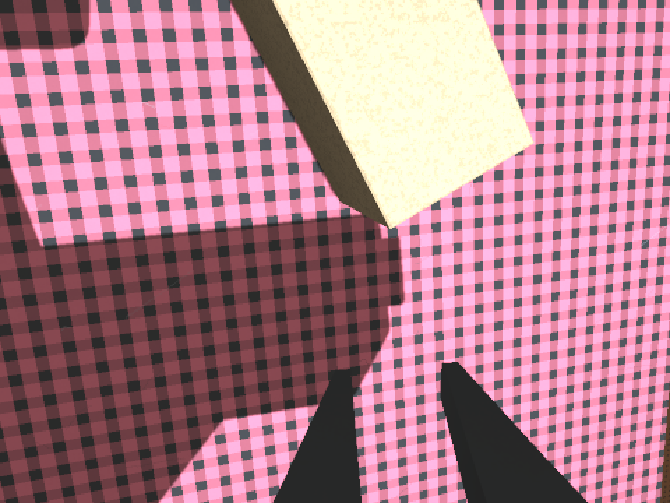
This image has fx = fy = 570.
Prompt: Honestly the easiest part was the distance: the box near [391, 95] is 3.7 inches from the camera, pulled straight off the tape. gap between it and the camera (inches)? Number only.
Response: 3.7

